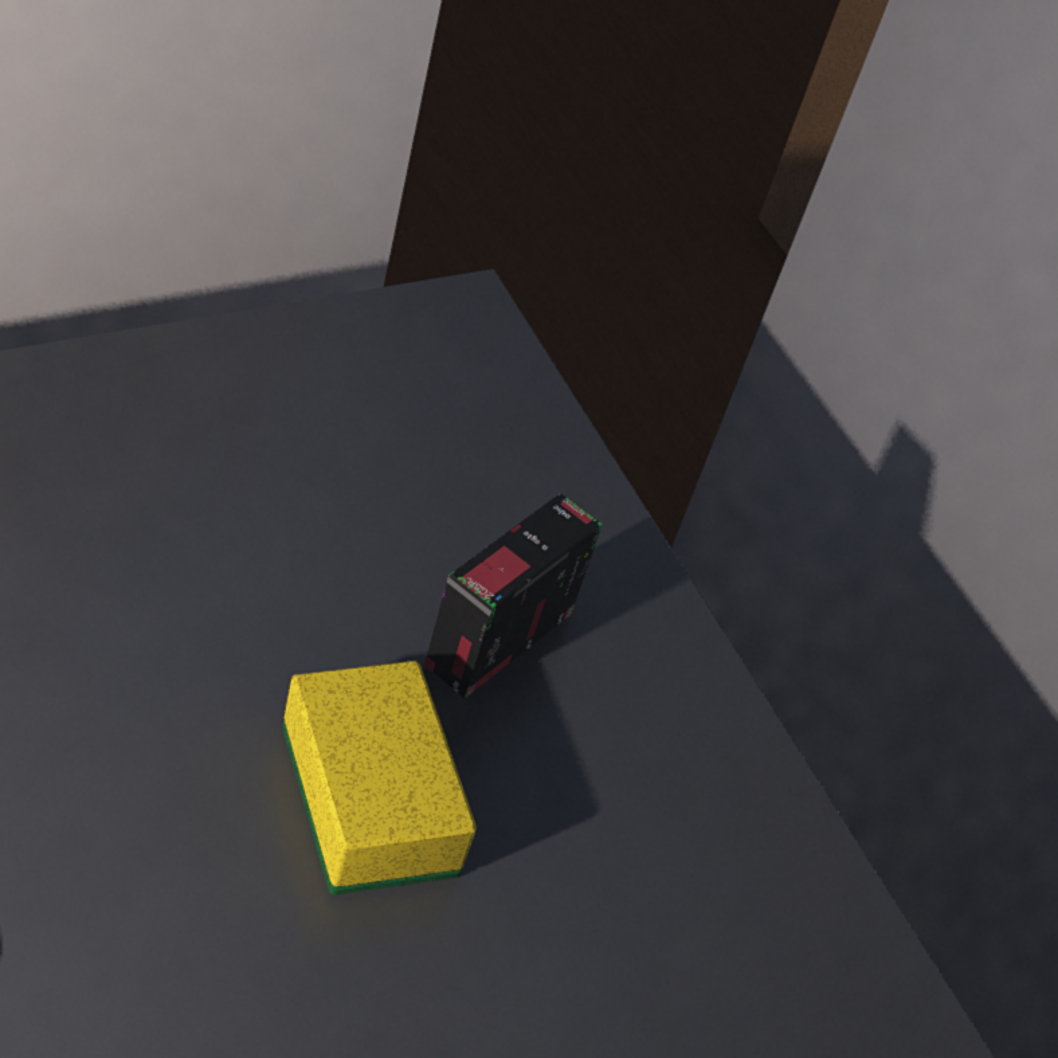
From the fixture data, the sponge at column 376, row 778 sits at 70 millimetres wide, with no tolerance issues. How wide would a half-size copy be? 35 millimetres
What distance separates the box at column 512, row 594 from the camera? 929 millimetres
